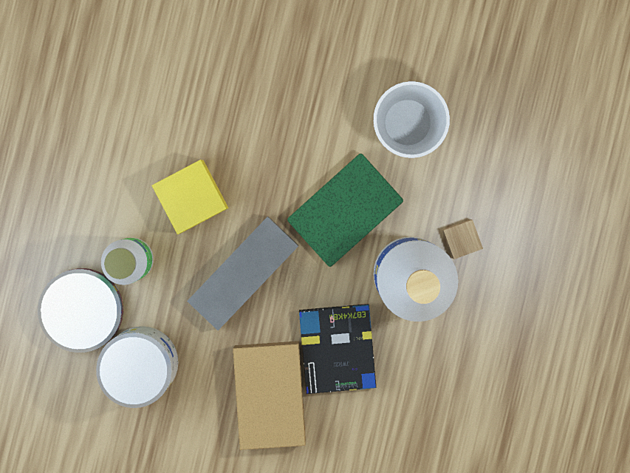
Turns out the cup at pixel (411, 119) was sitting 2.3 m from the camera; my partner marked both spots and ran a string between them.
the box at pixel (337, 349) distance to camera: 2.28 m
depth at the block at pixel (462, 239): 2.27 m
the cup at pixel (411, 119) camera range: 2.3 m
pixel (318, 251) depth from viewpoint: 2.28 m
